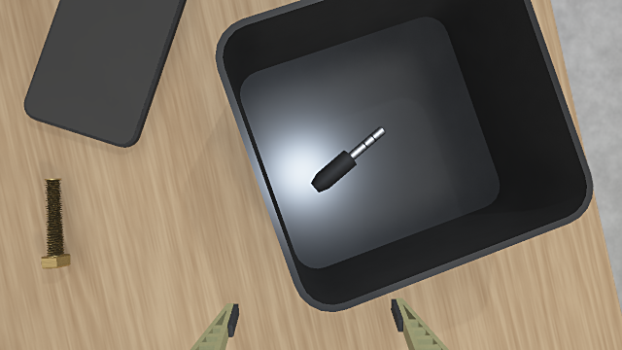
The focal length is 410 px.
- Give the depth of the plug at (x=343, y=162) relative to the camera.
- roughly 26.8 cm
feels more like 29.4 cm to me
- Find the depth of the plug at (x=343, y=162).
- roughly 26.8 cm
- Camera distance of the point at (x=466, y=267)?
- roughly 28.9 cm
